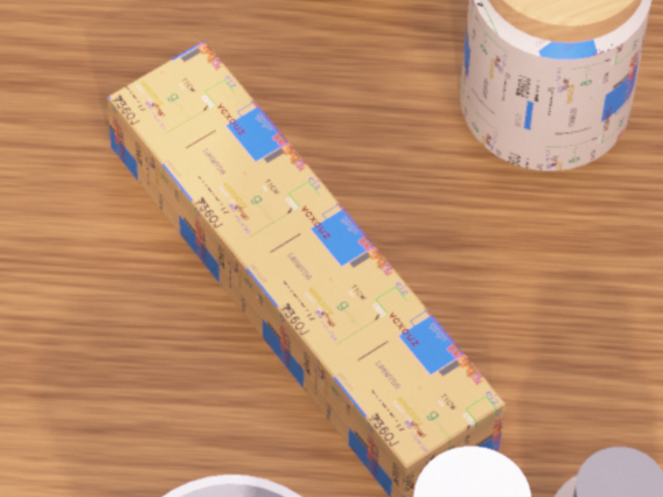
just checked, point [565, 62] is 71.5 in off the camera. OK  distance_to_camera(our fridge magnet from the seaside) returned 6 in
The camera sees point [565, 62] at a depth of 71.5 in.
